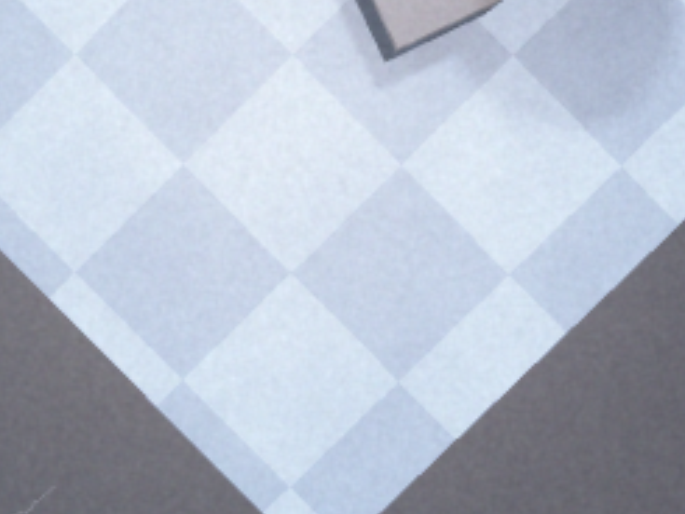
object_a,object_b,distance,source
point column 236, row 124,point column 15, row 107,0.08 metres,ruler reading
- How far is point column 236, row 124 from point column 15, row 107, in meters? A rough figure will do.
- 0.08 metres
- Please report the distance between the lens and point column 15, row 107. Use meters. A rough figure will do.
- 0.37 metres
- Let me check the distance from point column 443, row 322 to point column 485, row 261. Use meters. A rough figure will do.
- 0.03 metres
